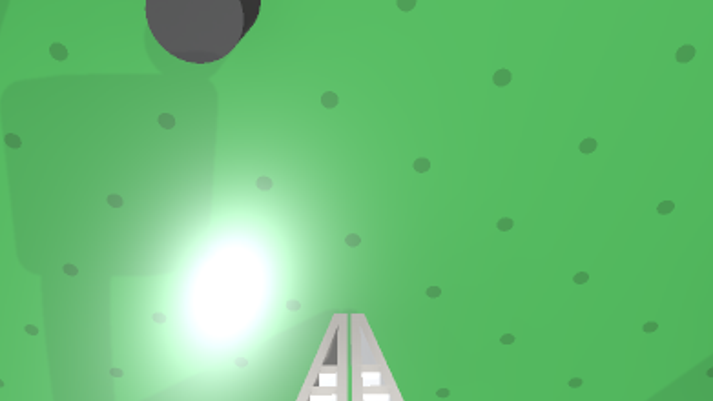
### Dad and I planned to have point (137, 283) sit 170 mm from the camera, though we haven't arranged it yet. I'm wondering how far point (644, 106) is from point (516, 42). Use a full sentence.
Measured in 3D, the distance from point (516, 42) to point (644, 106) is 28 mm.

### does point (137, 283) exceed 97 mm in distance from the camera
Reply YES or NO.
YES

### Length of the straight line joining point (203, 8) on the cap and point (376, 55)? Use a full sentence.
The vector from point (203, 8) on the cap to point (376, 55) has a length of 32 mm.

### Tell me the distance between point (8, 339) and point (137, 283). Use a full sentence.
Point (8, 339) and point (137, 283) are 39 mm apart.

